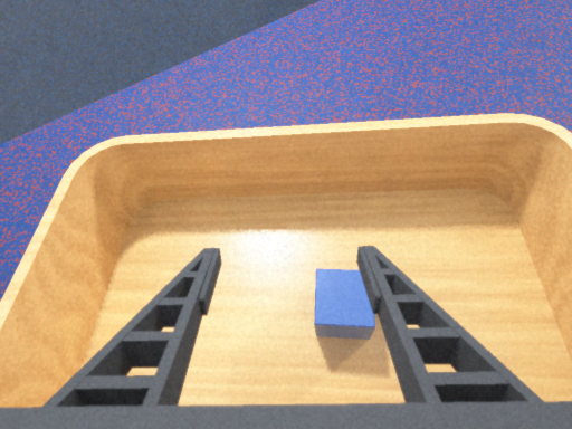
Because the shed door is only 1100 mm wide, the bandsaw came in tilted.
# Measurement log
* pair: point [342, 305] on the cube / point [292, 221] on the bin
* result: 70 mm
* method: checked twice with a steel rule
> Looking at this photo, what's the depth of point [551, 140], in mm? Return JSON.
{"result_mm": 150}
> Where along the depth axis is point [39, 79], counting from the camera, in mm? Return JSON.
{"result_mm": 2017}
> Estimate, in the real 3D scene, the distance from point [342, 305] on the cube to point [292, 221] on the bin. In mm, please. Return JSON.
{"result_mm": 70}
